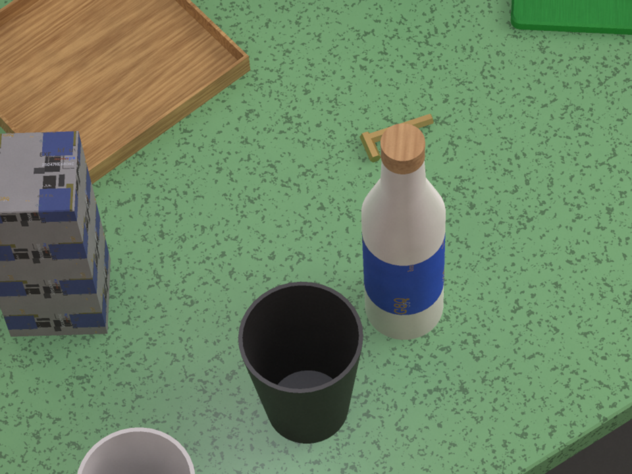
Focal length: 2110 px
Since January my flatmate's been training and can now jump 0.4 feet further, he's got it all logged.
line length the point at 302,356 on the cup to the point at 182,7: 1.2 feet
